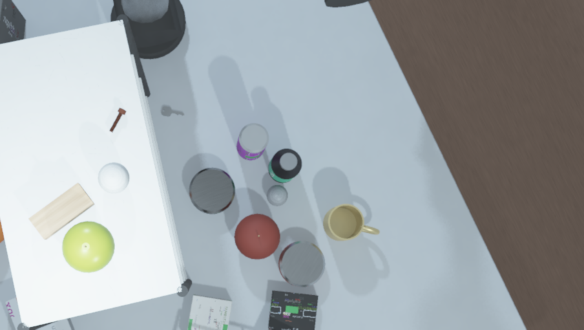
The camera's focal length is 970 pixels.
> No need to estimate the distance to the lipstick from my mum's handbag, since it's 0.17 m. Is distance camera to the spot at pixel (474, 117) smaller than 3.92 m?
Yep.
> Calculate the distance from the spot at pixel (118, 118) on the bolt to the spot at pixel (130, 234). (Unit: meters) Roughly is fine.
Straight line: 0.15 m.
